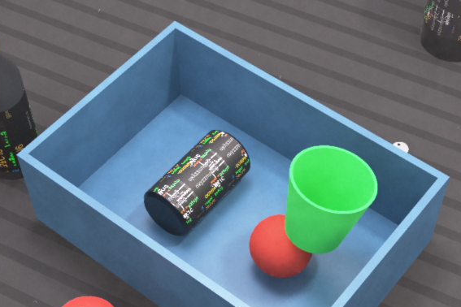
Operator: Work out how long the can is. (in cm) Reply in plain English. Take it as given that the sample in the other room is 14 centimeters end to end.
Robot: The overall length of the can works out to 13 centimeters.
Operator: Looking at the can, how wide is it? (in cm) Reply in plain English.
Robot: Measured across, the can comes to 6 centimeters.
